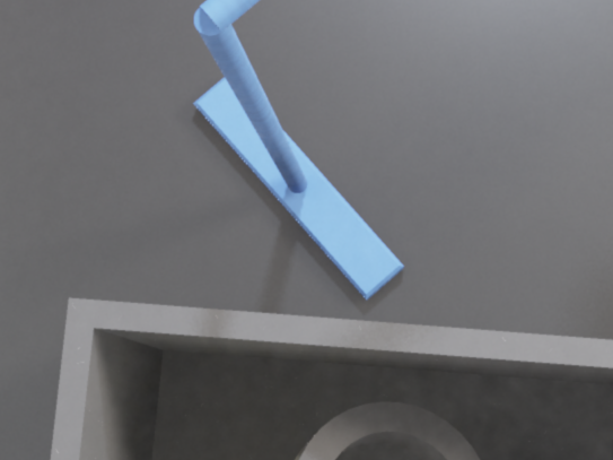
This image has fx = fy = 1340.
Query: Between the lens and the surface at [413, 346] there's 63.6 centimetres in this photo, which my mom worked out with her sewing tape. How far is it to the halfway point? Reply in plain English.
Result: That would be 31.8 centimetres.
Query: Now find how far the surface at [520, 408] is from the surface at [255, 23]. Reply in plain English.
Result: 28.9 centimetres
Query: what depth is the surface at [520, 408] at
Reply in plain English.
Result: Depth: 79 centimetres.
